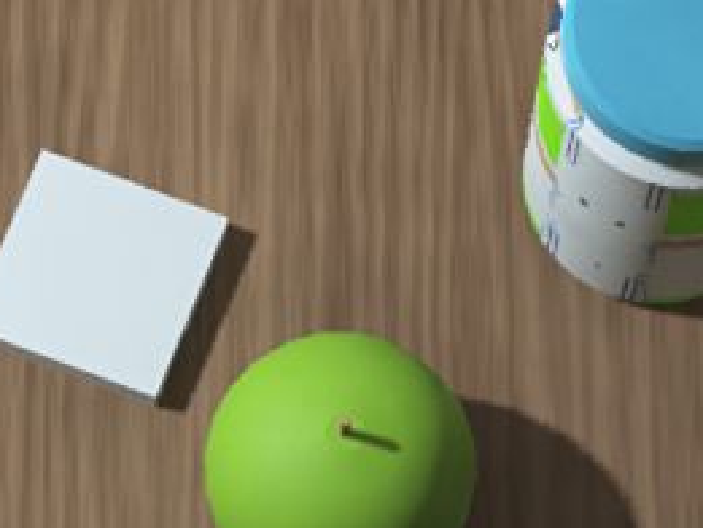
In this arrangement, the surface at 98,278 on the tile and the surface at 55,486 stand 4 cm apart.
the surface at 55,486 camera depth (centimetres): 102
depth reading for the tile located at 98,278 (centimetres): 102
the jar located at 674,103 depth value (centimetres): 95
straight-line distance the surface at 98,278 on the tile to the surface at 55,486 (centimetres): 4
